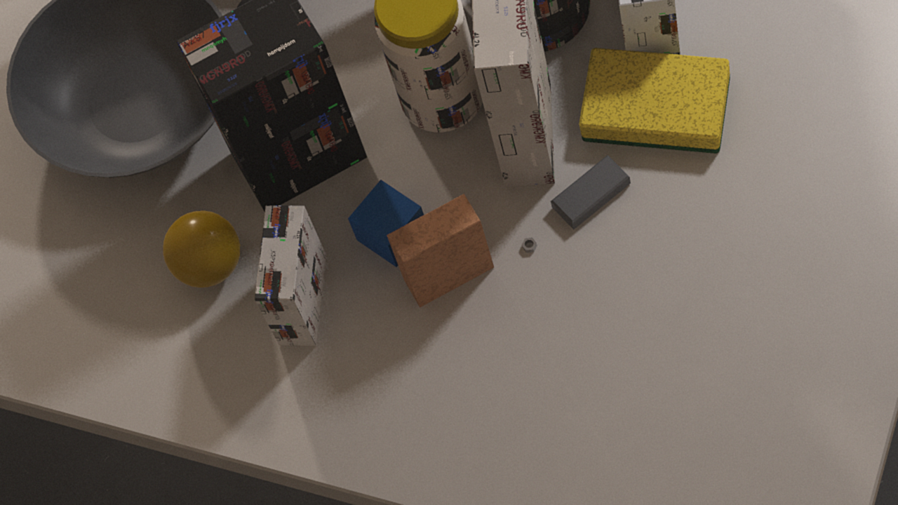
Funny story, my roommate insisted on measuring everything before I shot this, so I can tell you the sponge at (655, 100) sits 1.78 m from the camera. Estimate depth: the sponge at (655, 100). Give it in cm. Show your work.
Depth ≈ 178.0 cm (given)
There's nothing to calculate: the depth is 178.0 cm.
